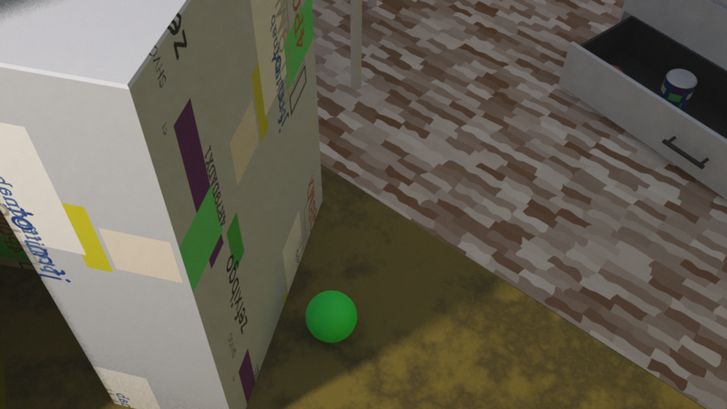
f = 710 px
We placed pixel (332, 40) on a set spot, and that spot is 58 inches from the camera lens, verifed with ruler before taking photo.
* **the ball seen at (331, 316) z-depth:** 10 inches
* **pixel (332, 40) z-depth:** 58 inches
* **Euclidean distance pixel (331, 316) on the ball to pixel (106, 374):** 3 inches
